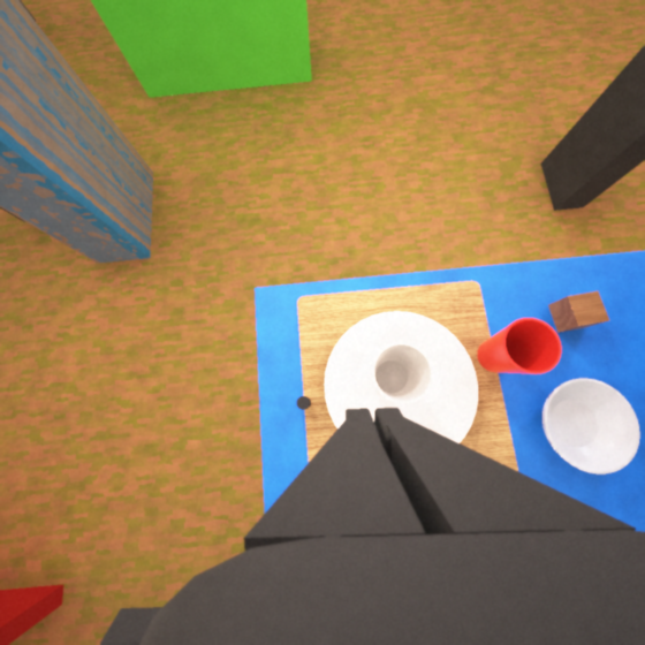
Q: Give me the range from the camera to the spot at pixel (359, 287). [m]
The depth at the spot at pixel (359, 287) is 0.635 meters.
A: 0.635 meters.
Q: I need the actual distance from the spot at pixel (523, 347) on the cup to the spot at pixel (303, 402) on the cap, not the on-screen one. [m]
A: ~0.379 meters.
